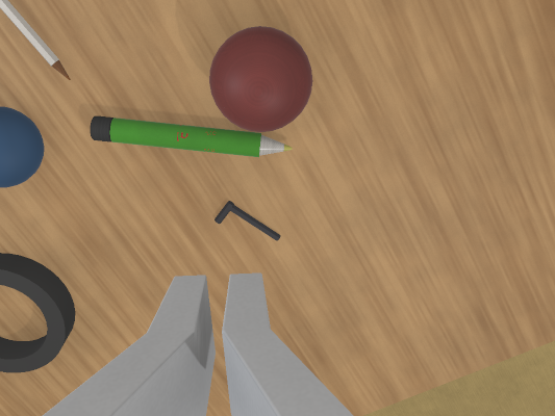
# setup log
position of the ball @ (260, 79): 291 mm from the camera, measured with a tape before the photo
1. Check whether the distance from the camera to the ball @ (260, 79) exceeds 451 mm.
No
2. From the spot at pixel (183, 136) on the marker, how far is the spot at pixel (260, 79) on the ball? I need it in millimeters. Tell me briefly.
82 mm
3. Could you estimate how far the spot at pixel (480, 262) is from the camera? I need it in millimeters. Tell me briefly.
404 mm.
